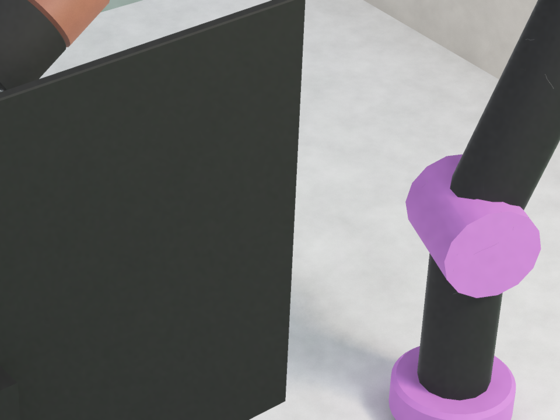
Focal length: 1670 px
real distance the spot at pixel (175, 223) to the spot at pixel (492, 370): 0.45 m
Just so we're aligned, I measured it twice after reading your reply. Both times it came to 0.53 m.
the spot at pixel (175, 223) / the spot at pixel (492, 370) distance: 0.53 m
